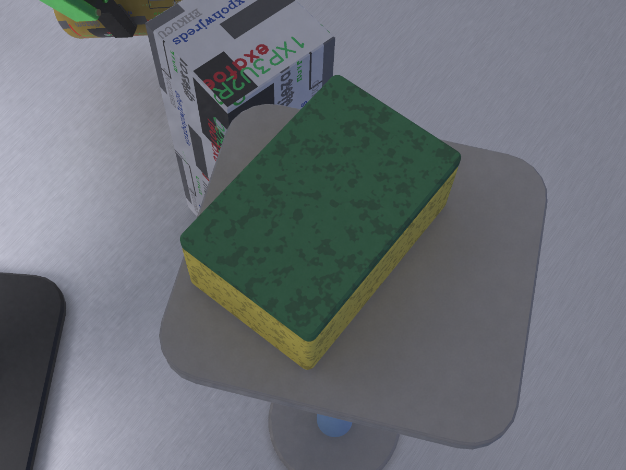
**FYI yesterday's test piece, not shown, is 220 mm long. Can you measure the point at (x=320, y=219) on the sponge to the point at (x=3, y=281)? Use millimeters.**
375 mm

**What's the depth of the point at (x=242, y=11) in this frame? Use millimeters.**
464 mm

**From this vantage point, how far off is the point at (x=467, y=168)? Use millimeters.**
361 mm

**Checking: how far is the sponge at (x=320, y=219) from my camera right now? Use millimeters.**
306 mm

